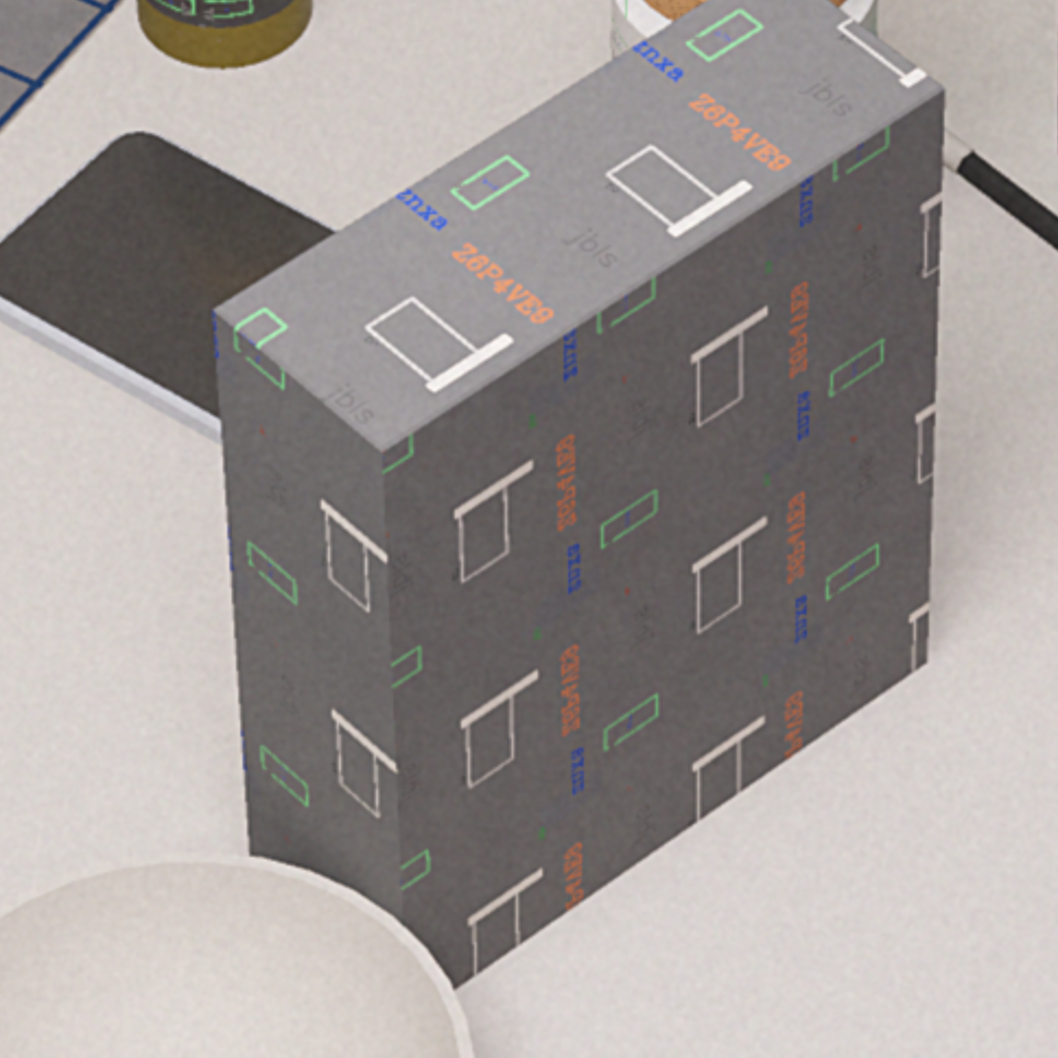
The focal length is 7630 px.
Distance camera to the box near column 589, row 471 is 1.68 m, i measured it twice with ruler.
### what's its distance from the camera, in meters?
1.68

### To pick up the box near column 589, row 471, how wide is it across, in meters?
0.19

